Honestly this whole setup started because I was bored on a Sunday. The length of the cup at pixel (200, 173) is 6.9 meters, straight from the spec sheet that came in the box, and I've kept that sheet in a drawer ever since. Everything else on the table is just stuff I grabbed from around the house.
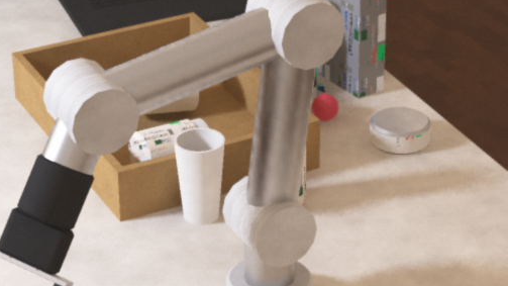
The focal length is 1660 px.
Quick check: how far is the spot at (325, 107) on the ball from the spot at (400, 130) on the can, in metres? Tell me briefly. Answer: Looks like 0.13 meters.
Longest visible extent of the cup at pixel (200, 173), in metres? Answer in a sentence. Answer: About 0.12 meters, going by the photo. Is 6.9 meters a typo?
